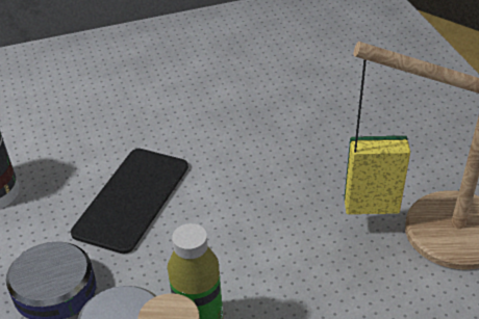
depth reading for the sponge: 737 mm
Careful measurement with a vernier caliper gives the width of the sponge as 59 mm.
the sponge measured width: 59 mm
